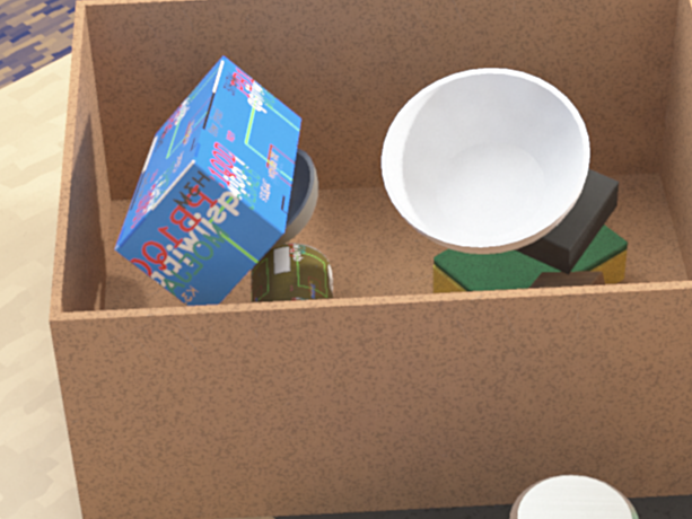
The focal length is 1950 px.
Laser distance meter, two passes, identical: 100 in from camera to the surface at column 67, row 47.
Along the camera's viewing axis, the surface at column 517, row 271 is 41.9 in out.
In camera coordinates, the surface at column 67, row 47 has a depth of 100 in.
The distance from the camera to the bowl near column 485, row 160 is 39.5 in.
